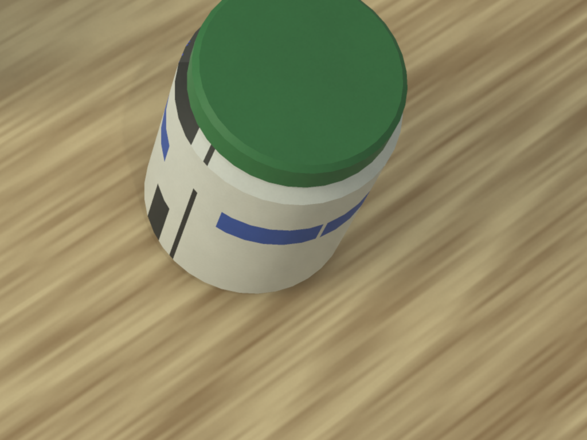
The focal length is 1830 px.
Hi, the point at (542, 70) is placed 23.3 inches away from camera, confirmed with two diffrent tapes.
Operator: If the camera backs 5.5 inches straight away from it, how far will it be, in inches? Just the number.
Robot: 28.8
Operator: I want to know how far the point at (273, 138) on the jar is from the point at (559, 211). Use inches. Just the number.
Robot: 5.6
